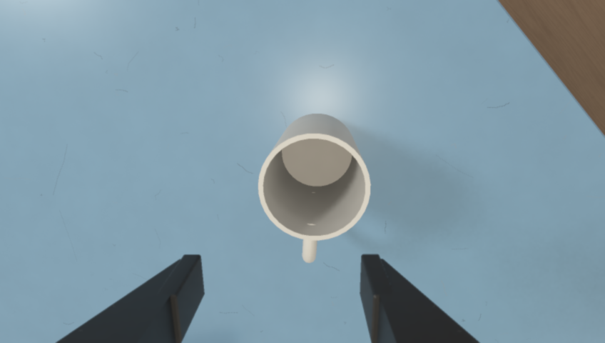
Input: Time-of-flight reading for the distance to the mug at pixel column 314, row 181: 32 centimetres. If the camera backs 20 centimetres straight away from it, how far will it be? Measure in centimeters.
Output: 52
